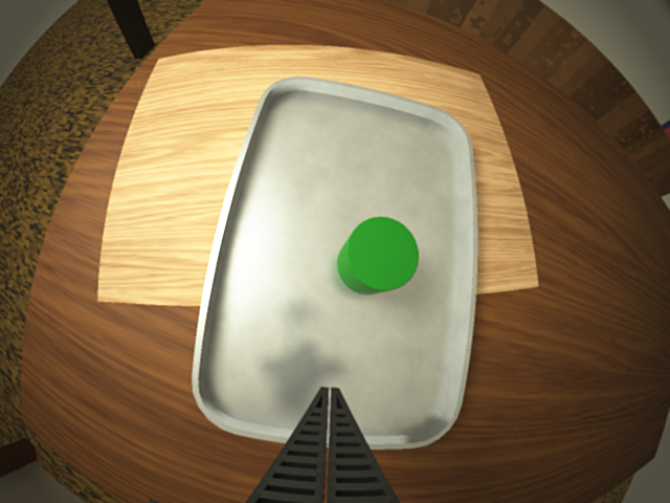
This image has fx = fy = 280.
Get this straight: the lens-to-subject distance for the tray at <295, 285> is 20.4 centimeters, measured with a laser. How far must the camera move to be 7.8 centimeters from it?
12.6 centimeters
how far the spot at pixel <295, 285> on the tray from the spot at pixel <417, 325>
10.1 centimeters
